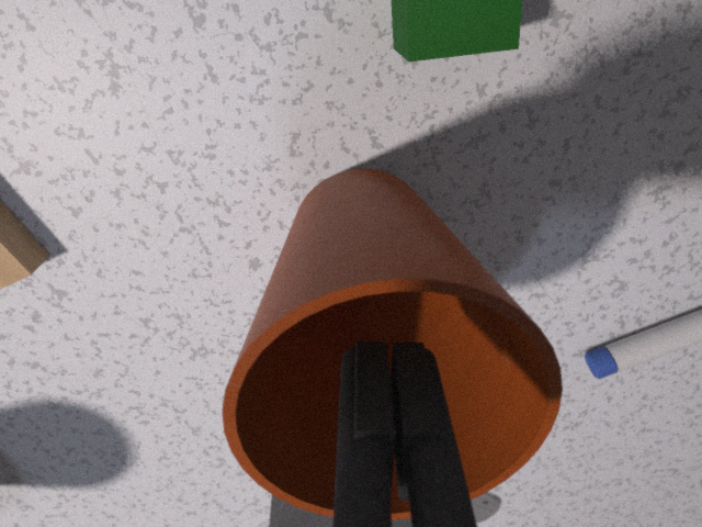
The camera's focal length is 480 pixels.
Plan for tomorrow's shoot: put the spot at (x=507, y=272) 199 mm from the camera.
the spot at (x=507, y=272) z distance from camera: 216 mm.
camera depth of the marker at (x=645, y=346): 228 mm.
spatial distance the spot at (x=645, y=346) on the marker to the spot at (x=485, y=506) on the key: 146 mm.
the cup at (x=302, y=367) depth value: 161 mm.
